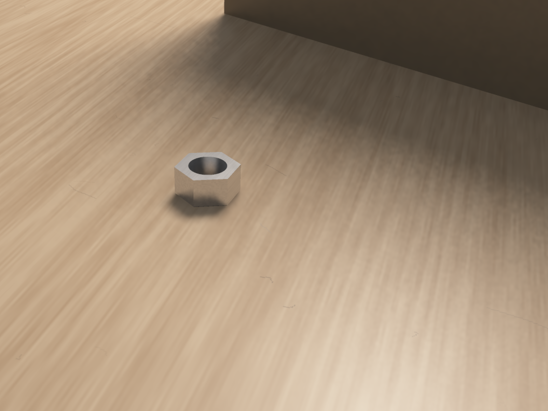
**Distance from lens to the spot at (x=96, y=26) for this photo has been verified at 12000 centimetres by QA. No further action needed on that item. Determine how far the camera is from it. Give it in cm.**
Roughly 40.3 centimetres. The 12000 centimetres figure must have the wrong number or unit.

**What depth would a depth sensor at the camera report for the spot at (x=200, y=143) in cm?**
29 centimetres.

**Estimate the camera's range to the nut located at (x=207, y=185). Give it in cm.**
24.6 centimetres.

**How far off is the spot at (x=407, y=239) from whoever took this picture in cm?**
23.8 centimetres.

